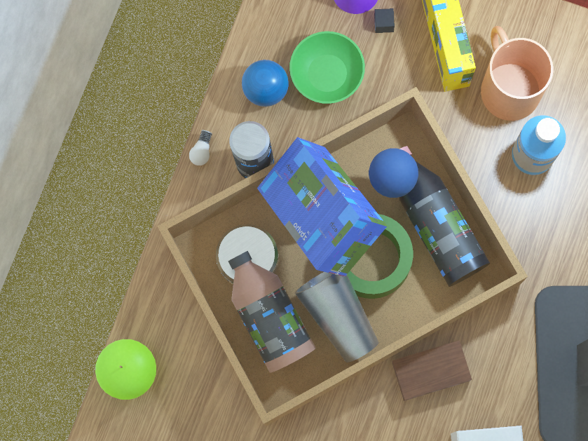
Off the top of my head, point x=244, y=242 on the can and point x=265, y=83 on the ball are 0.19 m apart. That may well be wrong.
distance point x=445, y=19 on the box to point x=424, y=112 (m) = 0.13
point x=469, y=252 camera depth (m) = 1.8
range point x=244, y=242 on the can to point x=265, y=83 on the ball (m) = 0.22
